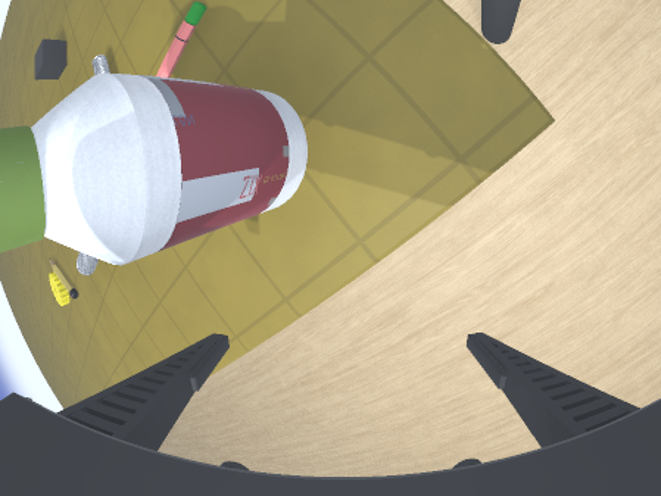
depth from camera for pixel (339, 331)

125 centimeters

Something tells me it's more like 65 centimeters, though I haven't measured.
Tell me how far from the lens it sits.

125 centimeters

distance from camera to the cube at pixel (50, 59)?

20 centimeters

